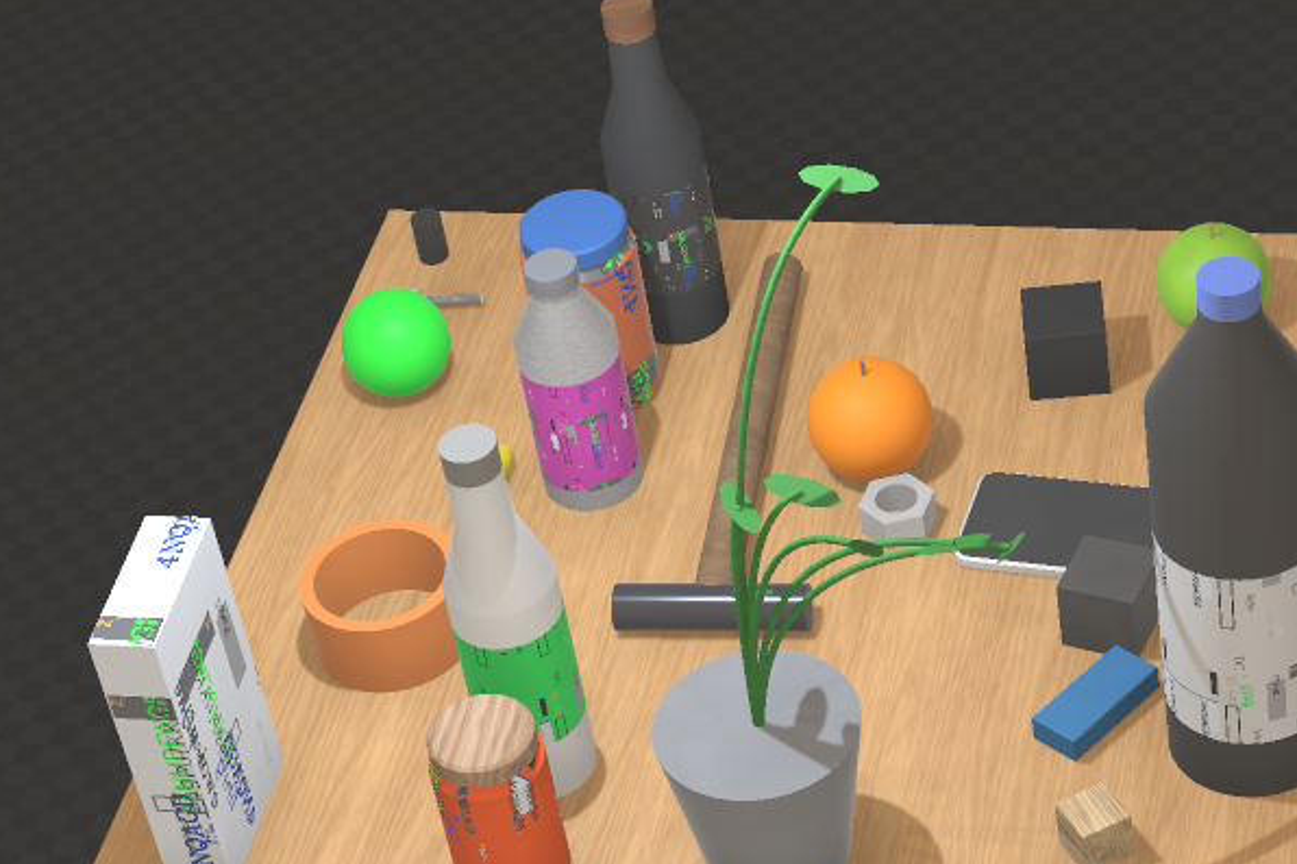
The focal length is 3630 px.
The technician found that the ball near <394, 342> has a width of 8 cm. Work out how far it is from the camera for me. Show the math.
Real size: about 8.0 cm (your figure)
Opposite edges: (342, 342), (449, 342)
Size in pixels = 449 - 342 = 107 px
Depth = focal length * real size / size in pixels = 3630 * 8.0 / 107 = 271.4 cm
